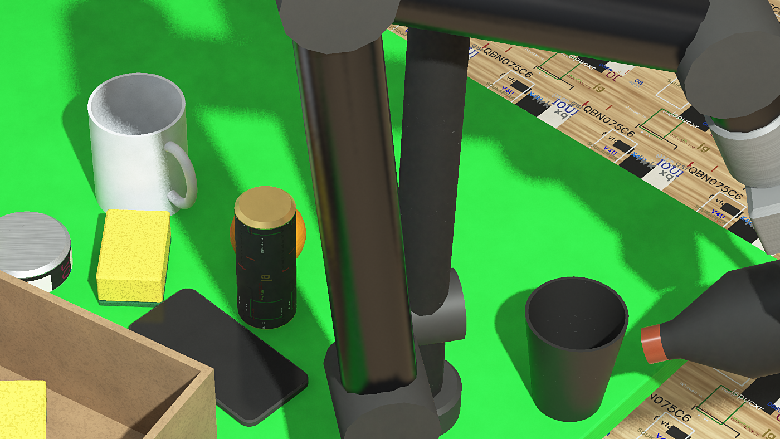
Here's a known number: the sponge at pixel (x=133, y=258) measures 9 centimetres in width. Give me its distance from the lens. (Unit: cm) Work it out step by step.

Real size = 9.0 cm (as stated)
Endpoints: (99, 257), (168, 259)
Apparent size = sqrt((168 - 99)^2 + (259 - 257)^2) = 69 px
Focal length: about 2280 px
Depth = focal length * real size / apparent size = 2280 * 9.0 / 69 = 297.4 cm
